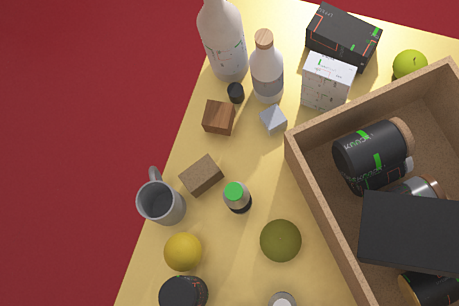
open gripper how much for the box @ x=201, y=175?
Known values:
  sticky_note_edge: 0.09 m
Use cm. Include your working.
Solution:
Depth ≈ 89.5 cm
Endpoints: (186, 187), (216, 164)
Span in pixels = √((216 - 186)² + (187 - 164)²) = 38 px
Focal length ≈ 510 px
Real span = depth · span in pixels / focal length = 89.5 · 38 / 510 = 6.7 cm
